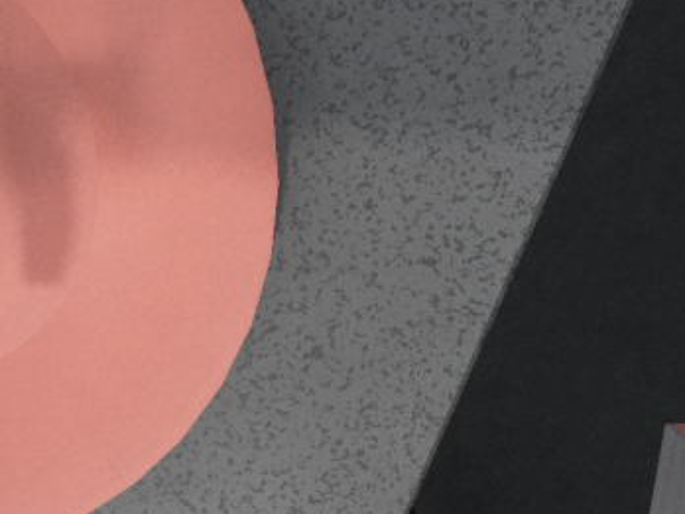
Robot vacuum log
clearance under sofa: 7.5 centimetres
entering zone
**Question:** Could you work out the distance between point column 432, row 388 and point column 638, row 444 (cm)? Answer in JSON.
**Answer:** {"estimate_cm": 45.4}

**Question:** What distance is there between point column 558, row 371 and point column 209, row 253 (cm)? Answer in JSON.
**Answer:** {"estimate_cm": 61.4}

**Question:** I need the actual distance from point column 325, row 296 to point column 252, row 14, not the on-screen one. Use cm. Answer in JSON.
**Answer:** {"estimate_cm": 6}

